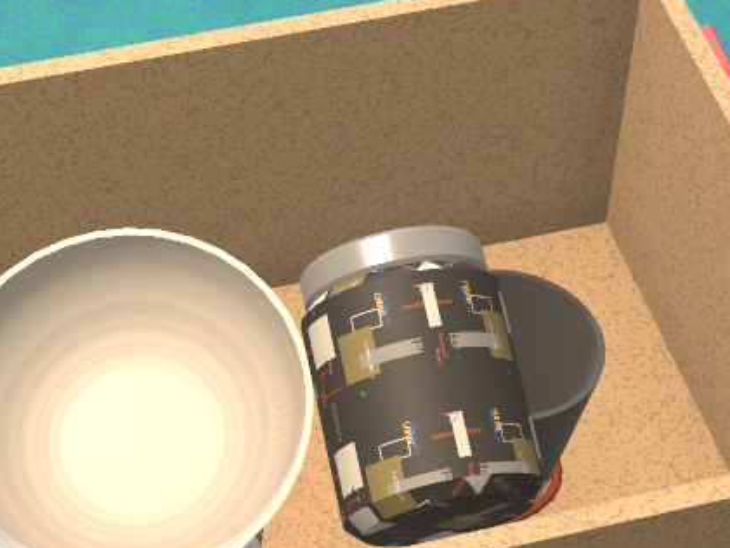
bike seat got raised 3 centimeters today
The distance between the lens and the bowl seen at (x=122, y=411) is 107.4 centimeters.
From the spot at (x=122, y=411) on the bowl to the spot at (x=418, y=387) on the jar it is 15.7 centimeters.
